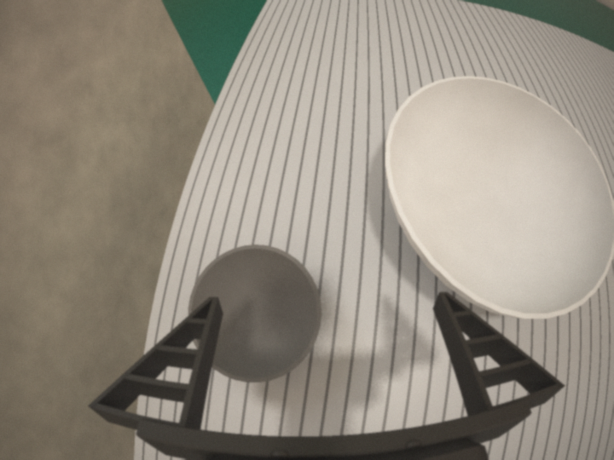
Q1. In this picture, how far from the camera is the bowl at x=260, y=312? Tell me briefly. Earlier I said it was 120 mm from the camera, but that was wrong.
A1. Around 214 mm.

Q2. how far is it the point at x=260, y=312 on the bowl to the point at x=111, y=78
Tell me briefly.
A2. Somewhere around 451 mm.

